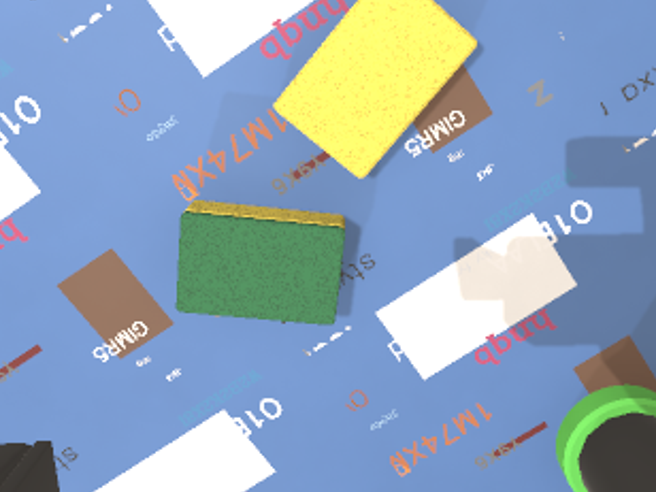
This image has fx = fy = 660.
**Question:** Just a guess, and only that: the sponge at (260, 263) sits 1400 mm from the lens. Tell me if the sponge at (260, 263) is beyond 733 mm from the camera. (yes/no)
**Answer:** No.

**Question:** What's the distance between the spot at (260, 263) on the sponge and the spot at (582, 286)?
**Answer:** 214 mm.

